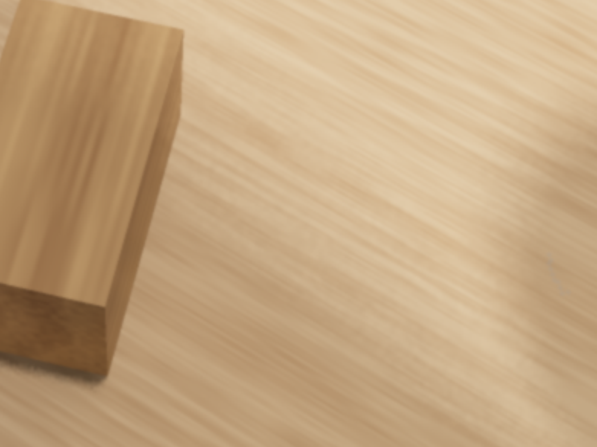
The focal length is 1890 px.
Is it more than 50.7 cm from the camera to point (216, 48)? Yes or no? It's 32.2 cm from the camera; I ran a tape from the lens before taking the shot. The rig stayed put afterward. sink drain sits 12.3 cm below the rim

No.

